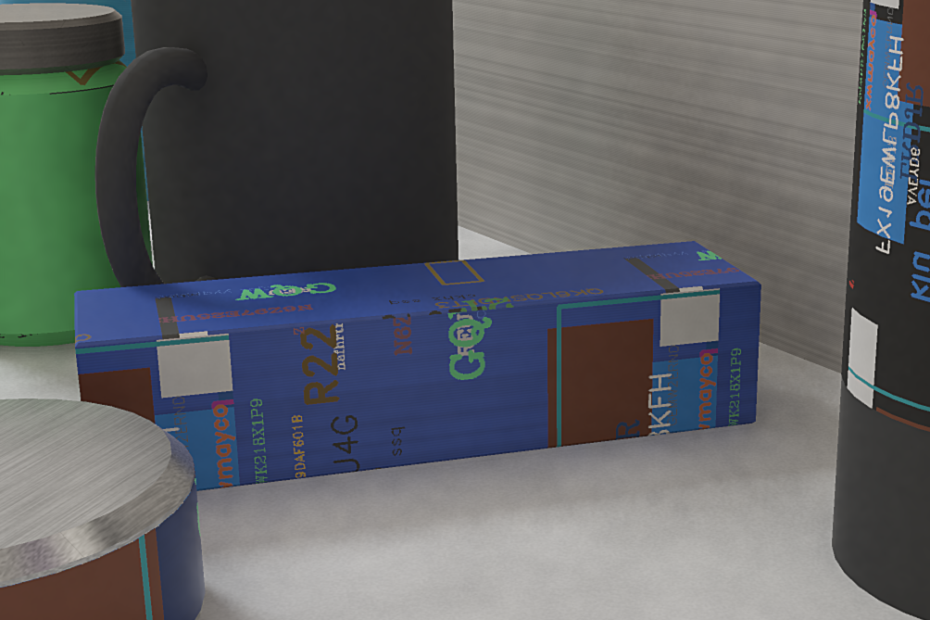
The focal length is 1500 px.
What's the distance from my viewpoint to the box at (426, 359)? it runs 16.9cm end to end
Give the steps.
Real size = 16.9 cm (as stated)
Opposite edges: (80, 395), (759, 340)
Apparent size = sqrt((759 - 80)**2 + (395 - 340)**2) = 681 px
Depth = focal length * real size / apparent size = 1500 * 16.9 / 681 = 37.2 cm
